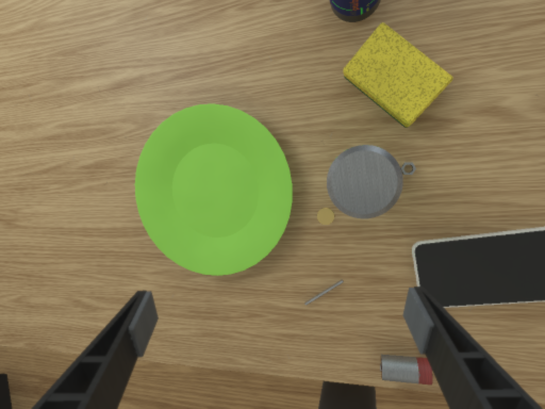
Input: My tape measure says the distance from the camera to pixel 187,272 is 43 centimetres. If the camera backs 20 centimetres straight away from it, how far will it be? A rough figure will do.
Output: 63 centimetres
